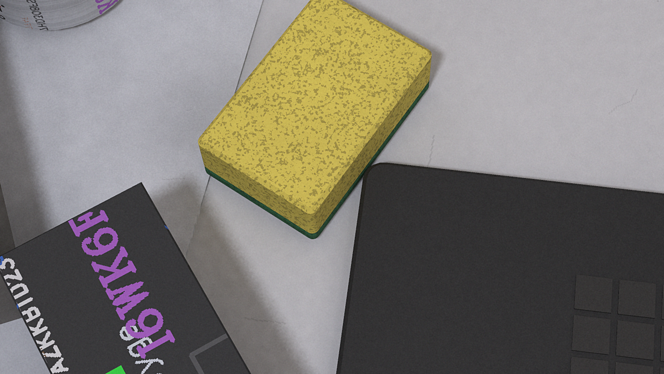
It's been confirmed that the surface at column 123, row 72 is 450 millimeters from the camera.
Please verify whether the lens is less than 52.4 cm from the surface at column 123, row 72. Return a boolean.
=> True
